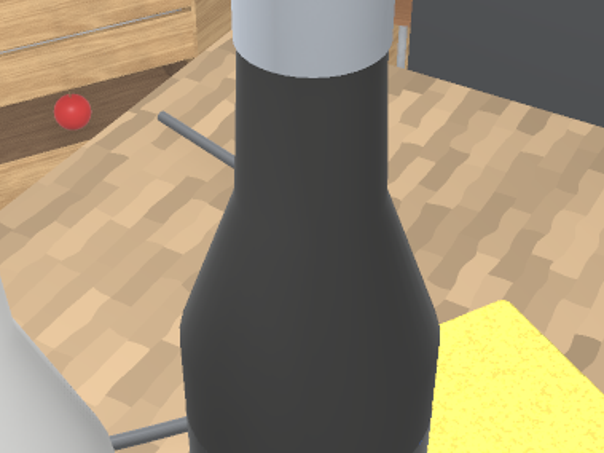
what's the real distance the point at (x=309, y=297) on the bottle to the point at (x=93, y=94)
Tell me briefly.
173.2 cm
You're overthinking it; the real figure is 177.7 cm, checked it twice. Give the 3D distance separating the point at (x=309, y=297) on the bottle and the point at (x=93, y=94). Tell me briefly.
Straight line: 177.7 cm.
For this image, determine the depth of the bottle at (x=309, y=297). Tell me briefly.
23 cm.
